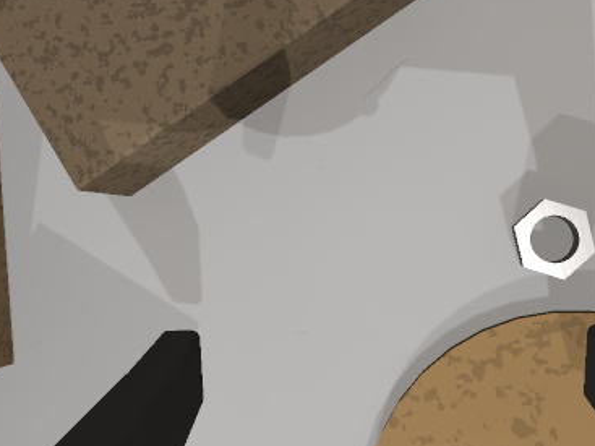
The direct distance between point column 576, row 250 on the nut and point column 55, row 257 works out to 5.1 inches.
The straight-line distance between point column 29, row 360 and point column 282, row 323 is 2.7 inches.
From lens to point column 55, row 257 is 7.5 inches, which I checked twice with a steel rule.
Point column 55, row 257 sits 7.5 inches from the camera.
